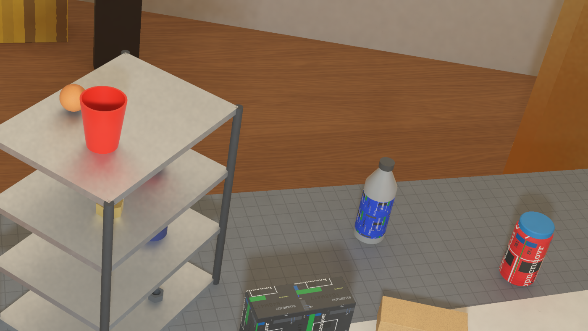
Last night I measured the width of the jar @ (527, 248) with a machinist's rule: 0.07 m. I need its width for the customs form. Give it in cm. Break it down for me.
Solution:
Real size = 7.0 cm (from the question)
No estimate is needed, so the answer is 7.0 cm.
